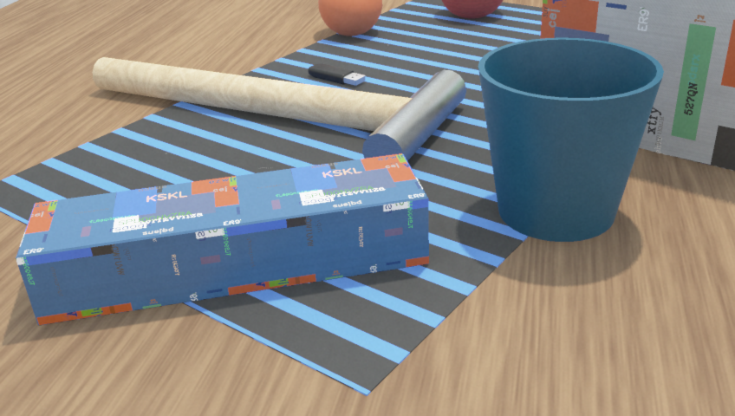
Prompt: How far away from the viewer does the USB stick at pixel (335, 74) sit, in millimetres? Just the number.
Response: 586

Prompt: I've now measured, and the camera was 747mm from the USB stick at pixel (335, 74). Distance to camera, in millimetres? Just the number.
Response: 747

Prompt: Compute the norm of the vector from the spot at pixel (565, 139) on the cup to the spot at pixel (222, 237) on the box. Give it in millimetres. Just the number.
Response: 205

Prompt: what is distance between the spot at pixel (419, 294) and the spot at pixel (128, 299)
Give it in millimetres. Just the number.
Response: 169

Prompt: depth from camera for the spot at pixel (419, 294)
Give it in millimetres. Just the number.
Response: 451

